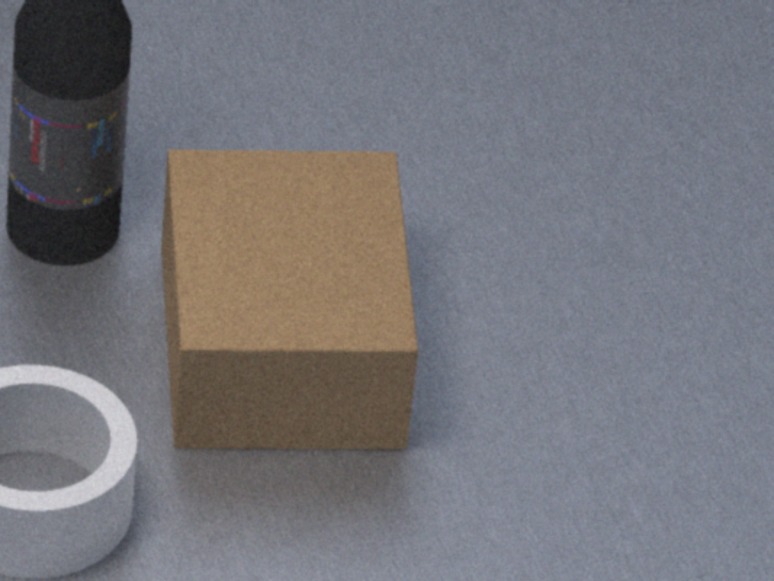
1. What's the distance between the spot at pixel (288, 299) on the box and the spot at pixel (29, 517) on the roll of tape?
They're about 0.18 m apart.
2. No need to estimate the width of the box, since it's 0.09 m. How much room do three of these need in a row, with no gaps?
Going by the figure you gave, it's 0.27 m.
